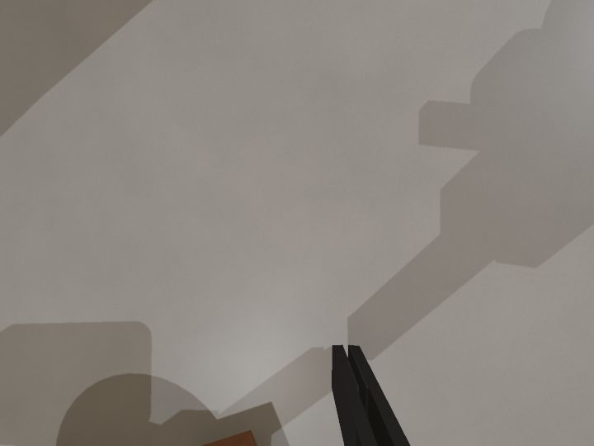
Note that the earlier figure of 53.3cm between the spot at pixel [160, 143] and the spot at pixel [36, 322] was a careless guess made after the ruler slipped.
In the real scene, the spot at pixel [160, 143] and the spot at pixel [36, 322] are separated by 9.8cm, point to point.
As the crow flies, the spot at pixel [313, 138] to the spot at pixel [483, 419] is 11.9cm.
